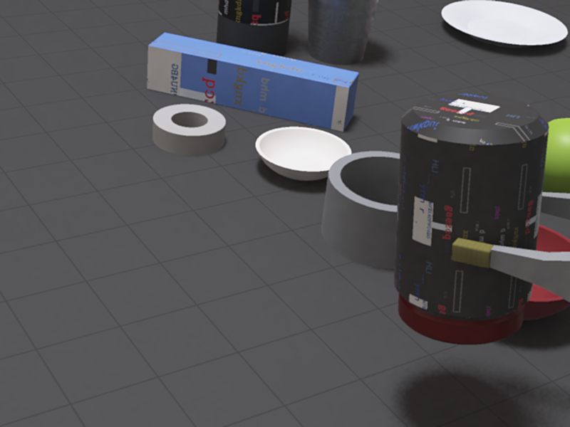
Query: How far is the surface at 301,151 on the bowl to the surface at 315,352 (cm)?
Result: 27 cm
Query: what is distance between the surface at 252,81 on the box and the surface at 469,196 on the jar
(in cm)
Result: 44.8 cm
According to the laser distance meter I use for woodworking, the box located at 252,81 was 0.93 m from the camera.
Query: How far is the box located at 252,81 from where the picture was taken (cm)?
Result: 93 cm
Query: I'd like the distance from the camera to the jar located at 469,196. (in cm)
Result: 51.4 cm
